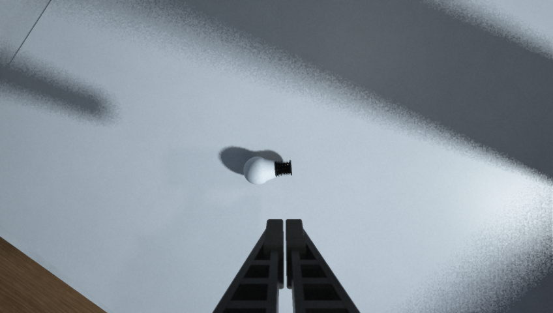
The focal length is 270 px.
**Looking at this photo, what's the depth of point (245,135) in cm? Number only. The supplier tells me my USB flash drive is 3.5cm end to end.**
20.3

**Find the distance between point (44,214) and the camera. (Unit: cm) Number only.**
22.2

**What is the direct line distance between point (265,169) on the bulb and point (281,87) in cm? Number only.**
6.1

